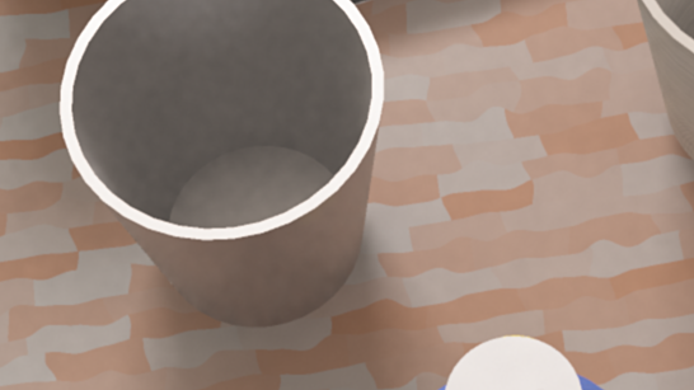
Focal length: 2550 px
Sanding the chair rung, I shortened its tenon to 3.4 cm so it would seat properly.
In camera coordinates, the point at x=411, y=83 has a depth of 79.7 cm.
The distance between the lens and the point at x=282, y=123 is 77.6 cm.
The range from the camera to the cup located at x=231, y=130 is 77.9 cm.
